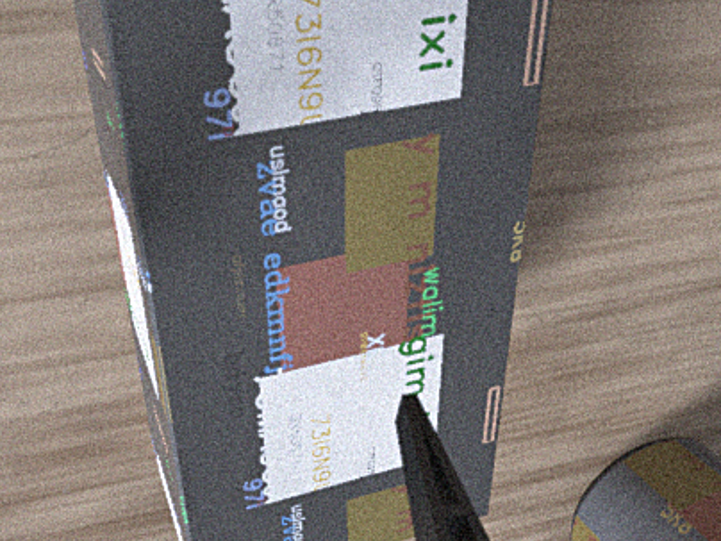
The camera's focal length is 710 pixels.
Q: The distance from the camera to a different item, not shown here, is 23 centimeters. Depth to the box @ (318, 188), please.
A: 14 centimeters
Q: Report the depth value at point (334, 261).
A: 15 centimeters
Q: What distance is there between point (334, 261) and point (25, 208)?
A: 9 centimeters
